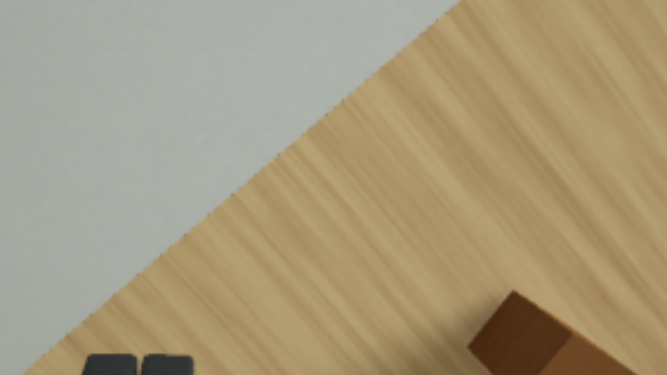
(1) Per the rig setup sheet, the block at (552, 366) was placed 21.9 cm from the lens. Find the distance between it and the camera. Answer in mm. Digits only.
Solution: 219
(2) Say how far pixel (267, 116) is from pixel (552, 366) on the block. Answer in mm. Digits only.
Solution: 117
